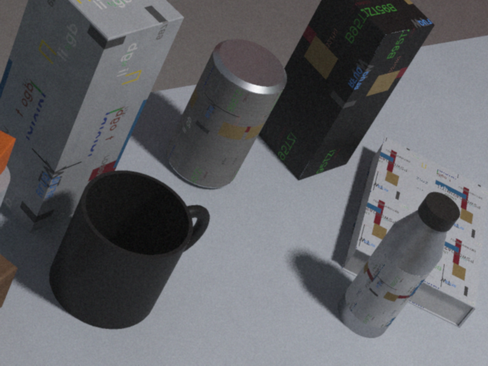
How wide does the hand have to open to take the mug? The mug: about 81mm.
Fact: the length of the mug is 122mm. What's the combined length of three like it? It works out to 366mm.
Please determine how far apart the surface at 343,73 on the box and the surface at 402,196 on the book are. It comes to 148mm.
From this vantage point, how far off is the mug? It's 795mm away.
